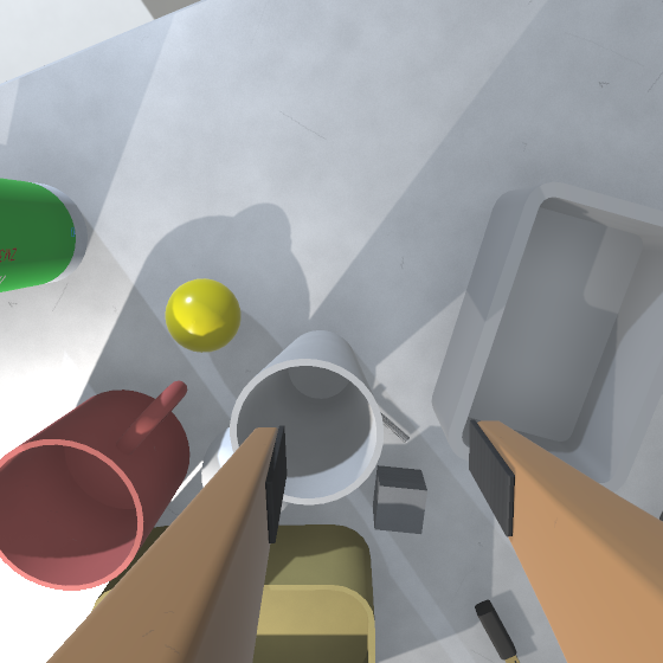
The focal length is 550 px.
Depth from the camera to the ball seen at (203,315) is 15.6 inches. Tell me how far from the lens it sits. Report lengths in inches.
It's 15.6 inches, as stated.
